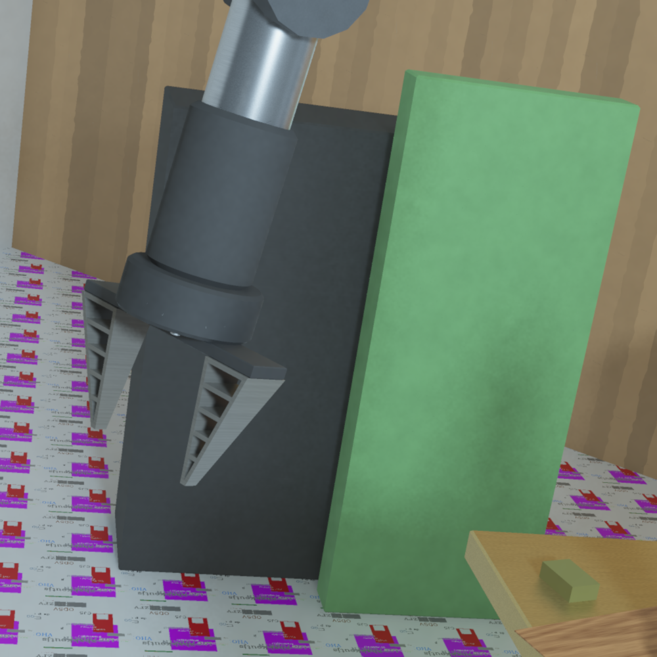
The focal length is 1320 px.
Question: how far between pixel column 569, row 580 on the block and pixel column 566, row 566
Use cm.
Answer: 2.4 cm

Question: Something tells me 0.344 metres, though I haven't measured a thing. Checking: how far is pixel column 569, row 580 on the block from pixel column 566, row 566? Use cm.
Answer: 2.4 cm

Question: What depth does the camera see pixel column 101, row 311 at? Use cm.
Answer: 66.3 cm

